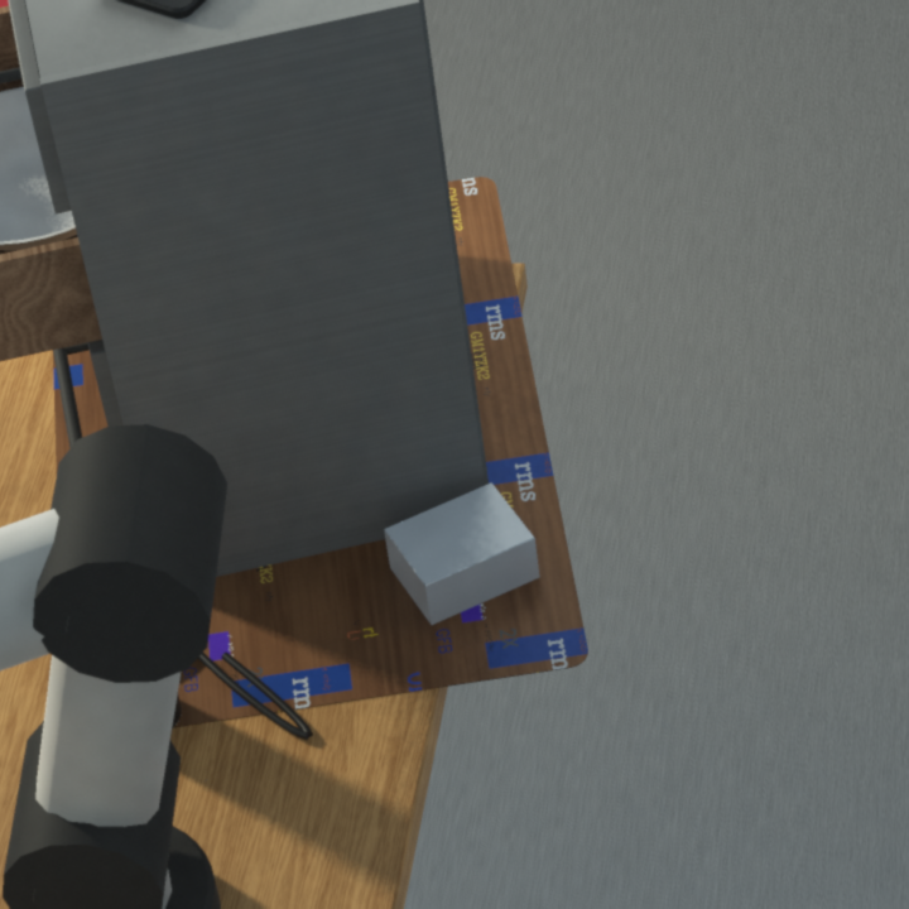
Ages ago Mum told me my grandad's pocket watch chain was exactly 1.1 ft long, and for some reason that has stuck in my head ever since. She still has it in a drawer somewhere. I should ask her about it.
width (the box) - 0.3 ft
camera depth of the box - 7.5 ft
